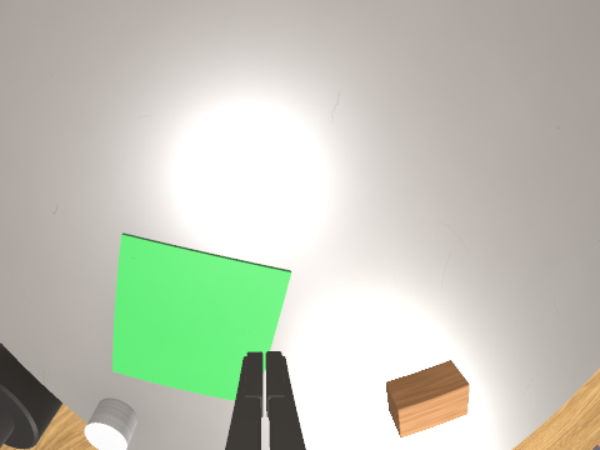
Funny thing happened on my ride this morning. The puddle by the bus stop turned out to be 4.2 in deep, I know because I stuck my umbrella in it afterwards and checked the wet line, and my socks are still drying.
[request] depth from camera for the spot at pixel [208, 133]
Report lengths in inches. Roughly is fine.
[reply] About 8 in.
